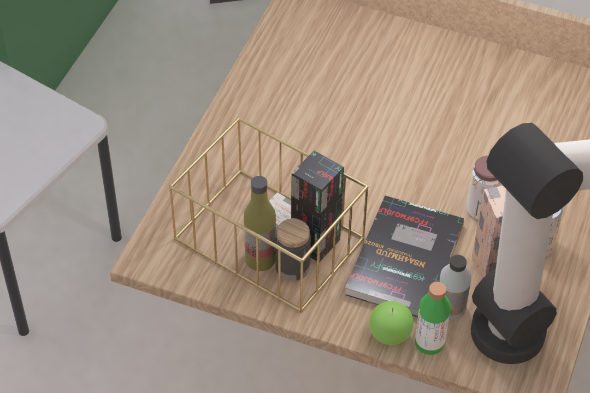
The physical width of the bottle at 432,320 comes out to 0.2 feet.
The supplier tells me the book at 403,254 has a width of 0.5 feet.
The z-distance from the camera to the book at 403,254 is 8.4 feet.
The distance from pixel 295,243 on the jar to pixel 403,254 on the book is 0.7 feet.
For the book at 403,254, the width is 0.5 feet.
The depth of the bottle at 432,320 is 7.8 feet.
